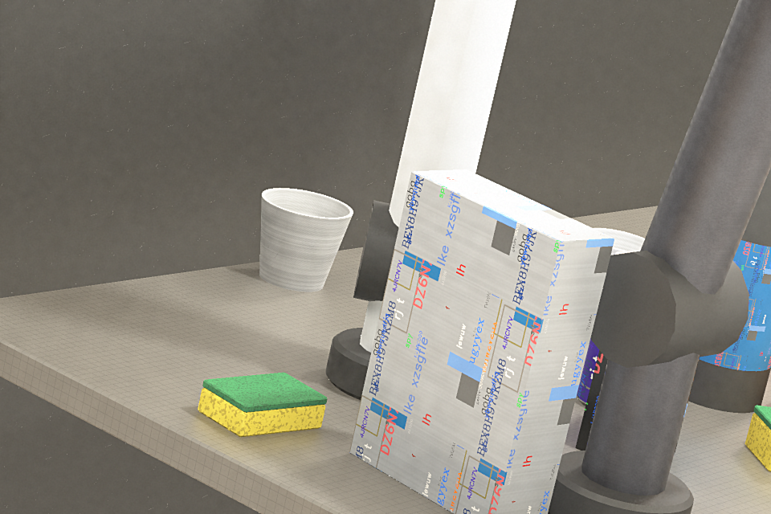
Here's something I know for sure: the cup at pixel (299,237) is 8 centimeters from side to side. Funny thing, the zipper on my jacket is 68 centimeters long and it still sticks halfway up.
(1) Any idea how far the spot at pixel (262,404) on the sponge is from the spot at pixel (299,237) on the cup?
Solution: 43 centimeters
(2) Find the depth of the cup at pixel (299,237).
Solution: 275 centimeters
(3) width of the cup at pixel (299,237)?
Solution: 8 centimeters
